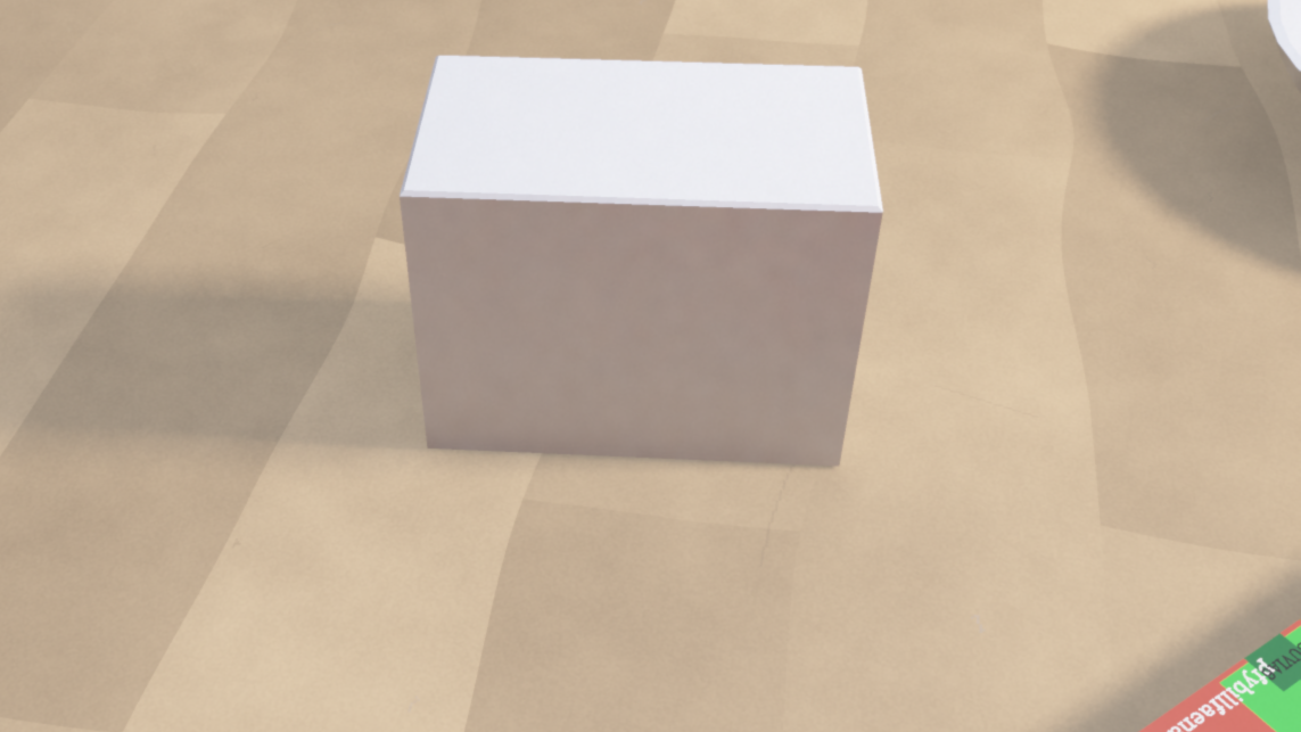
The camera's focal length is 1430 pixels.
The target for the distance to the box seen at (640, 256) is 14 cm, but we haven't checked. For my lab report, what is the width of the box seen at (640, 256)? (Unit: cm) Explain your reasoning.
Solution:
Distance from the camera: about 26.2 cm
Endpoints: (405, 247), (871, 267)
Span in pixels = sqrt((871 - 405)^2 + (267 - 247)^2) = 466 px
True span = distance from the camera * span in pixels / focal length = 26.2 * 466 / 1430 = 8.5 cm
